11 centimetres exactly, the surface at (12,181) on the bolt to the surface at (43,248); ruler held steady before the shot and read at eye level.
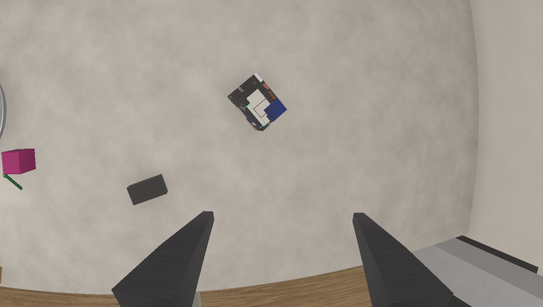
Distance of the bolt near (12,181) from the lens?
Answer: 29.9 centimetres
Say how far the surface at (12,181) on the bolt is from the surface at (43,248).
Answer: 11 centimetres
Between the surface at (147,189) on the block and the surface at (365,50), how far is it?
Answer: 38.1 centimetres
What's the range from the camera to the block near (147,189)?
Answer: 34.6 centimetres
